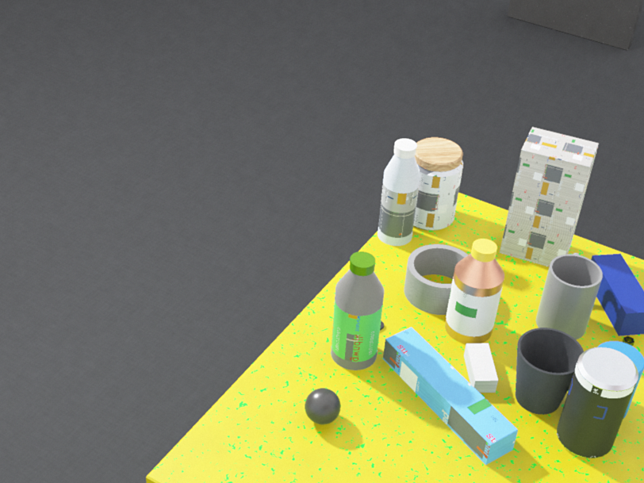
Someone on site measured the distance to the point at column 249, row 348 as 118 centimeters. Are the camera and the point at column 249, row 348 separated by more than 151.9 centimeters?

No.

